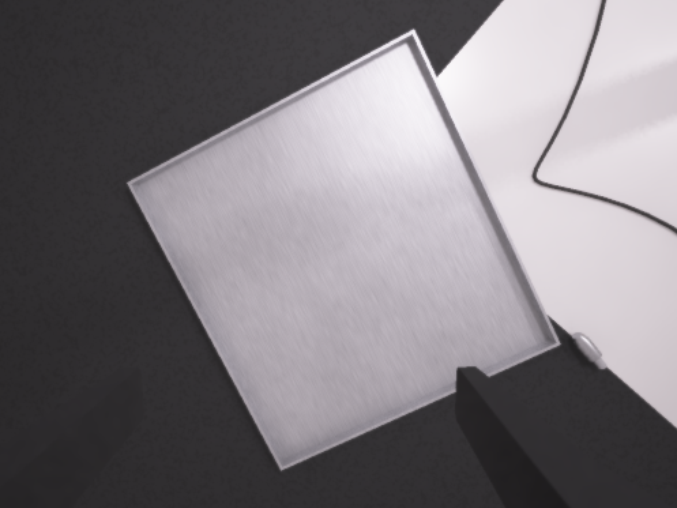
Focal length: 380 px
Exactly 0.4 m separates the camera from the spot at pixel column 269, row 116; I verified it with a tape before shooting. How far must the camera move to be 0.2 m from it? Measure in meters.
0.2 m
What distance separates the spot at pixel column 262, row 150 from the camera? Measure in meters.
0.404 m
